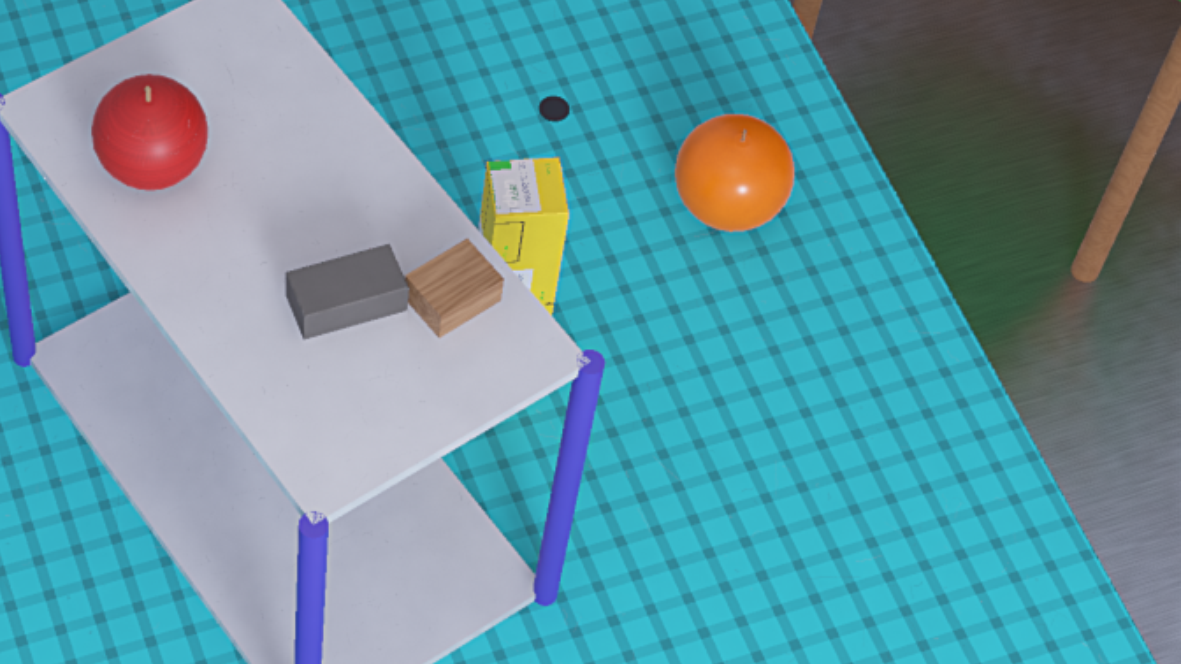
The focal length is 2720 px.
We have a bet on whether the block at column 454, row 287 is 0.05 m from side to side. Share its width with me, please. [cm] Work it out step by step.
Depth ≈ 145.3 cm
Edges: (415, 311), (490, 265)
Apparent size = √((490 - 415)² + (311 - 265)²) = 88 px
True size = depth × apparent size / focal length = 145.3 × 88 / 2720 = 4.7 cm
